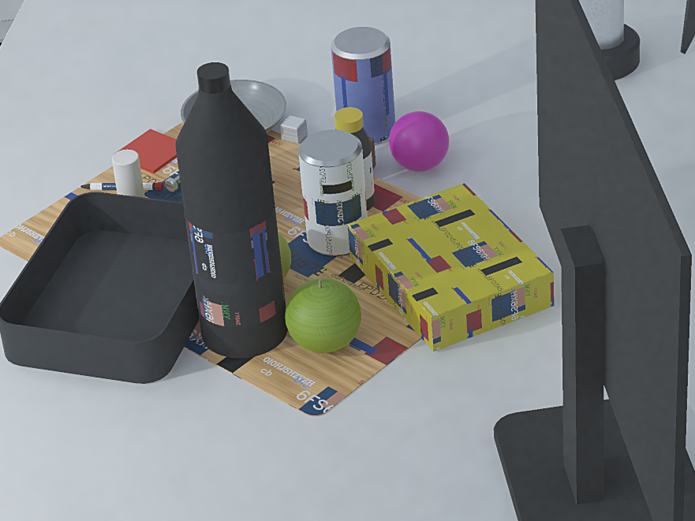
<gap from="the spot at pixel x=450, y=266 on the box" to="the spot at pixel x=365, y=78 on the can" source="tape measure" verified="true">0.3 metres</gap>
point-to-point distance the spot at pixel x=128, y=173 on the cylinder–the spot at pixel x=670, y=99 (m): 0.6
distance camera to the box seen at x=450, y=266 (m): 2.2
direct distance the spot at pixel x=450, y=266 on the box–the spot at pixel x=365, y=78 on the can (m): 0.3
